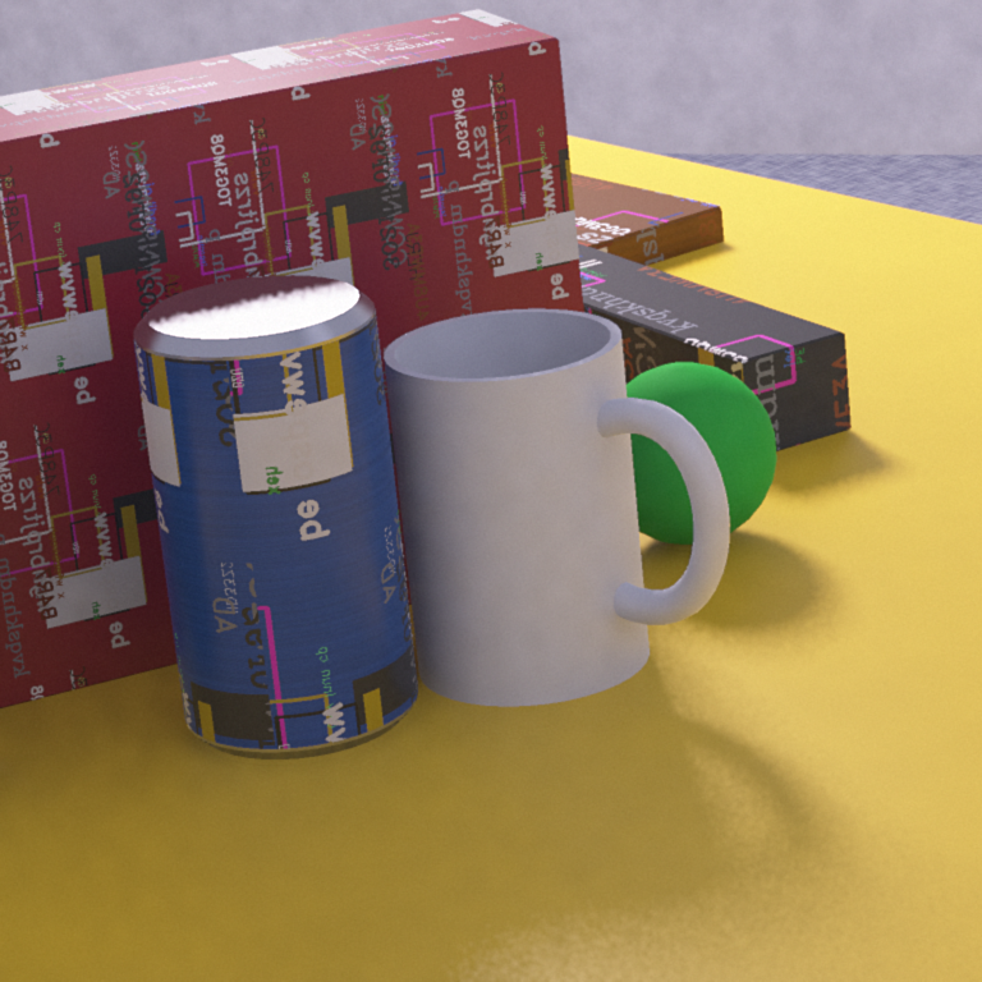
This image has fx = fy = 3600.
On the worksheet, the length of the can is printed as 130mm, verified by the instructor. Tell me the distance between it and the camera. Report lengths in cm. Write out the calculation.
True size ≈ 13.0 cm (as stated)
Edge pixels: (248, 277), (312, 756)
Size in pixels = √((312 - 248)² + (756 - 277)²) = 483 px
Depth = focal length · true size / size in pixels = 3600 · 13.0 / 483 = 96.9 cm
